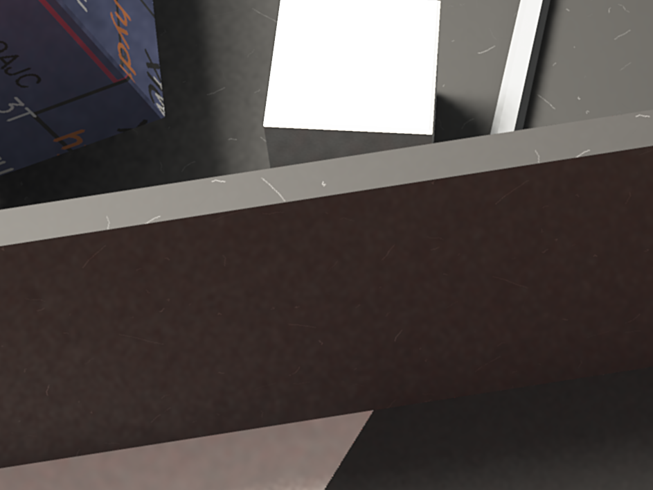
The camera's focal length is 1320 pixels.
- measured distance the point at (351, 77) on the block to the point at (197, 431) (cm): 10.8
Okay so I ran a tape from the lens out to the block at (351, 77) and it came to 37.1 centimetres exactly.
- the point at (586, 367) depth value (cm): 37.1
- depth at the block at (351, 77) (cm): 37.1
